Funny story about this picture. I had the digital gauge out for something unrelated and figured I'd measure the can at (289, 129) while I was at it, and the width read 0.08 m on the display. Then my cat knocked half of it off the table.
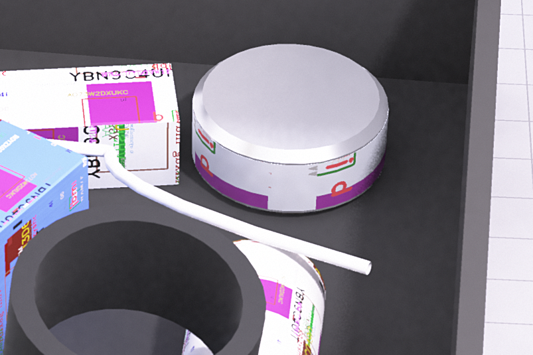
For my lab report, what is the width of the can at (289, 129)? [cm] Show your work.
True size ≈ 8.0 cm, as given
No estimate is needed, so the answer is 8.0 cm.
